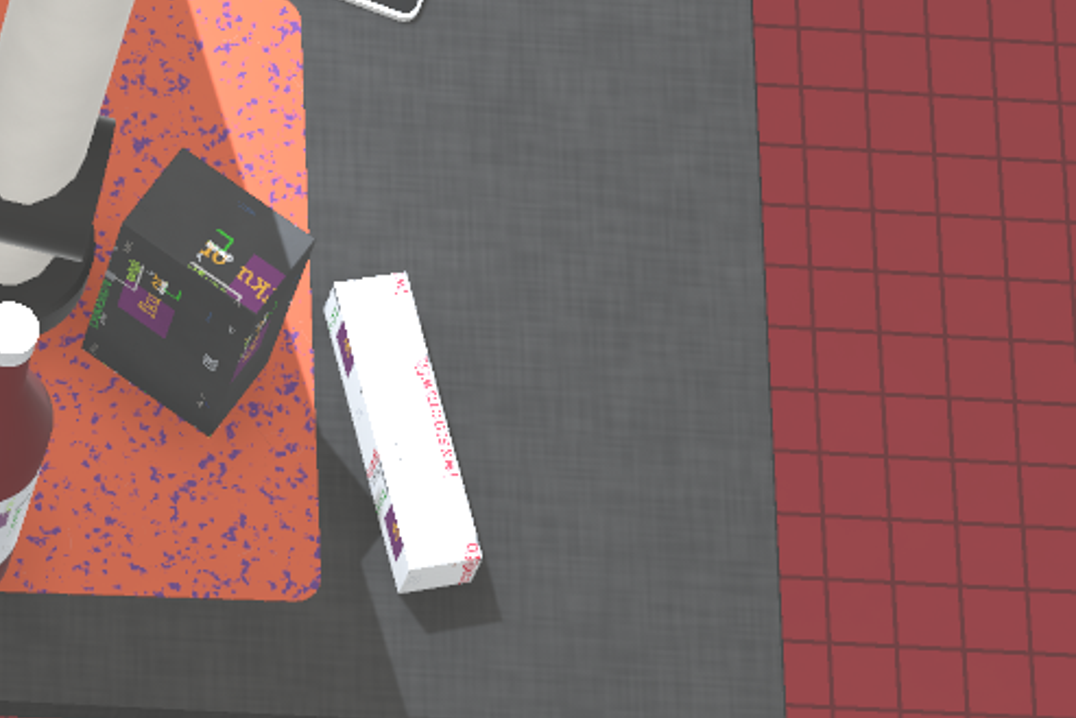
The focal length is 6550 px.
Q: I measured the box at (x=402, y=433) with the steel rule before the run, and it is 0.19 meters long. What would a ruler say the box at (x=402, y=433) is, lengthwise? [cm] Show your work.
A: True span ≈ 19.0 cm (your figure)
No estimate is needed, so the answer is 19.0 cm.
